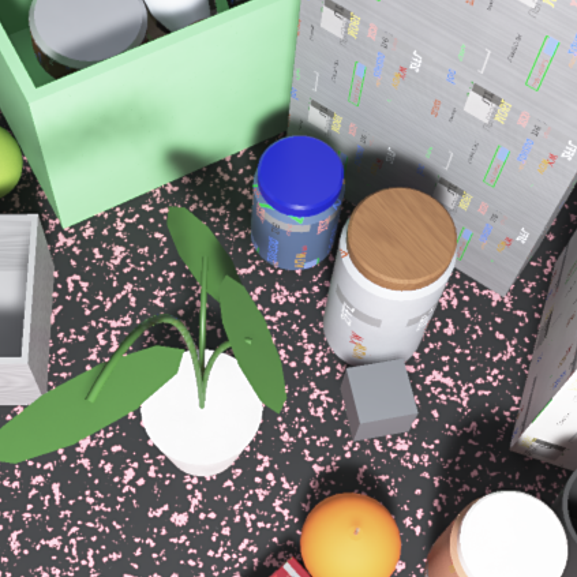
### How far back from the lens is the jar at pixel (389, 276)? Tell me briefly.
678 mm or so.

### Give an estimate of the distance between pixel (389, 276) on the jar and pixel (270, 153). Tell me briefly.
~152 mm

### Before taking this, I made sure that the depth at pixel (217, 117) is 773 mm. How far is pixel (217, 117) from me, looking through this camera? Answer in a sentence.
The camera is 773 mm from pixel (217, 117).

